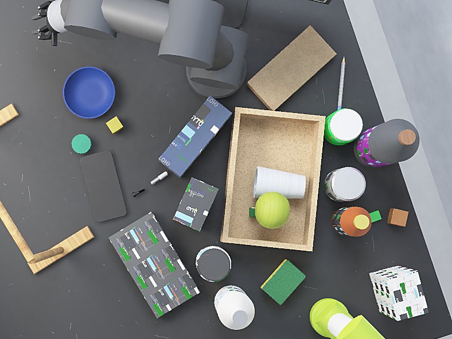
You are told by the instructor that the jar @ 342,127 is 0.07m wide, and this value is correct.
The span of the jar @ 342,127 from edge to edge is 0.07m.
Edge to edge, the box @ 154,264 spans 0.1m.
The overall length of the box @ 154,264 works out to 0.18m.
